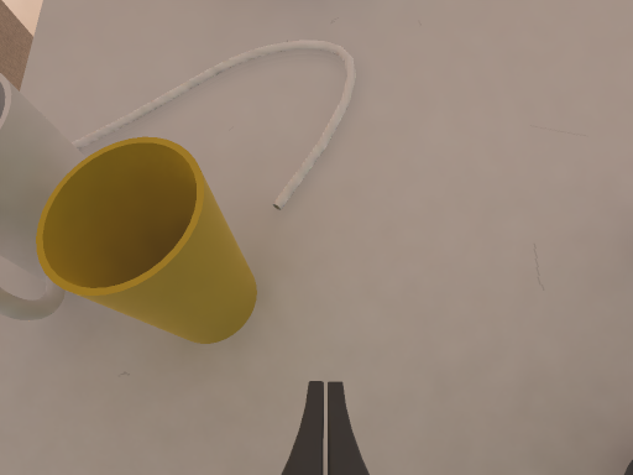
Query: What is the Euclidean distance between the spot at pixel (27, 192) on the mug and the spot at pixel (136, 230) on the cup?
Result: They're about 2 inches apart.
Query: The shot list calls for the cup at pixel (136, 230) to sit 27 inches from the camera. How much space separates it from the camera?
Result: That's 10.4 inches.
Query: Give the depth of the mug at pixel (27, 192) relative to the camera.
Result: I'd say 9.7 inches.
